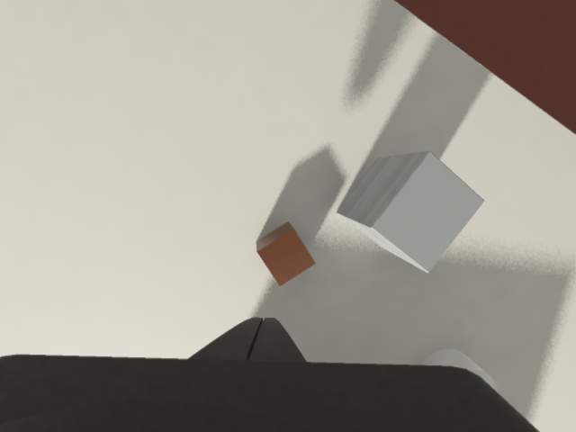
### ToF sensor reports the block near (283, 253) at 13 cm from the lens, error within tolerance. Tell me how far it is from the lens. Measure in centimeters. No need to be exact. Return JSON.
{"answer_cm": 13}

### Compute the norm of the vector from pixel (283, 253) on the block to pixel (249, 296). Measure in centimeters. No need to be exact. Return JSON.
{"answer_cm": 4}

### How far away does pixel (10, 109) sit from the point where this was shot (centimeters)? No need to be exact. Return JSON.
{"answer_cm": 13}

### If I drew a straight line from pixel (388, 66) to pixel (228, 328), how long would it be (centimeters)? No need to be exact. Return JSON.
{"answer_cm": 16}

